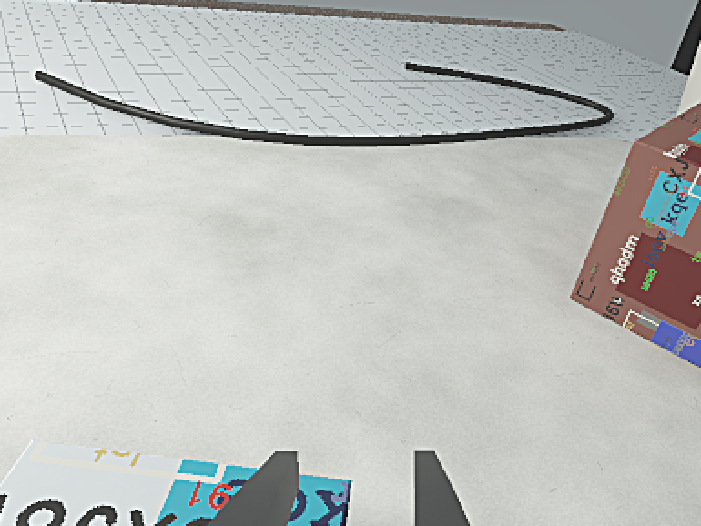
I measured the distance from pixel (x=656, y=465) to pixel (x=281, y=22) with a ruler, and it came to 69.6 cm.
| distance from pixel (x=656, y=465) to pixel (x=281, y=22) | 69.6 cm. |
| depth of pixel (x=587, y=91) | 70 cm. |
